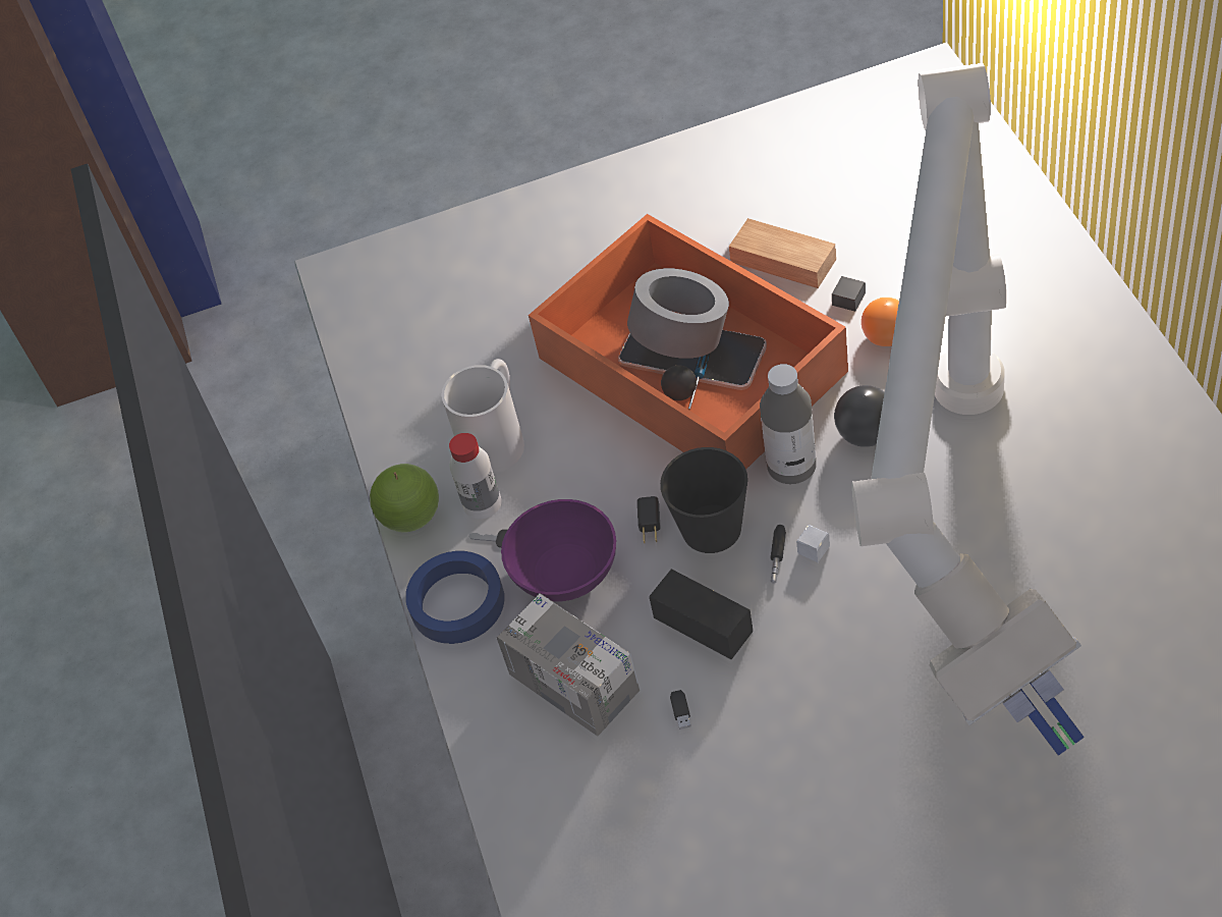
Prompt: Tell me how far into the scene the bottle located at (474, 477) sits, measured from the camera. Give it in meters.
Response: 1.95 m

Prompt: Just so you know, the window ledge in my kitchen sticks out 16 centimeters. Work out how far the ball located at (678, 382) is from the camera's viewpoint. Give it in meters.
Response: 2.02 m

